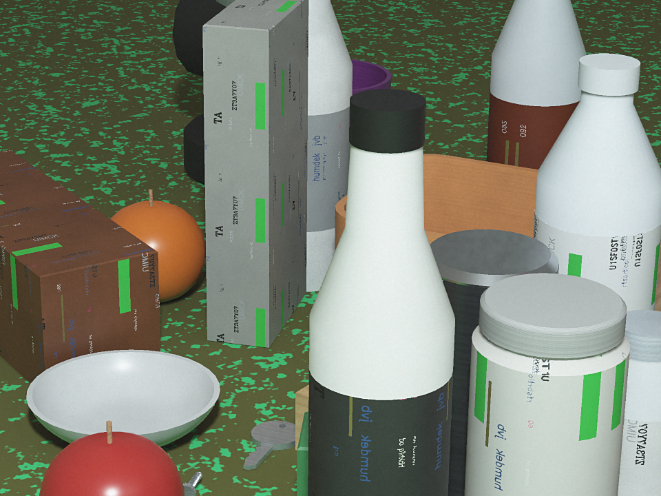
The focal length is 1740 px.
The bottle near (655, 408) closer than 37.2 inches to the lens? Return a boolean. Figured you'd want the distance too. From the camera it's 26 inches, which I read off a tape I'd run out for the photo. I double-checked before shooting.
True.
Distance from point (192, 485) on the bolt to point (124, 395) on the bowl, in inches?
3.5 inches
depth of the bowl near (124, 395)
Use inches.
30.5 inches.
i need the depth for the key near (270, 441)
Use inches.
29.1 inches from the camera.
